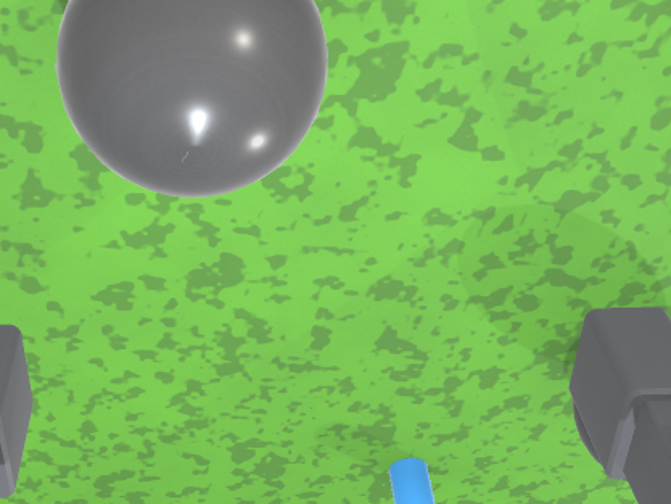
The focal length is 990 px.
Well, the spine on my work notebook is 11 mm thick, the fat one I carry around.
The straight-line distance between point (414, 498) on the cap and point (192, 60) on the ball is 279 mm.
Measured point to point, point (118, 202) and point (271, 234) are 53 mm apart.
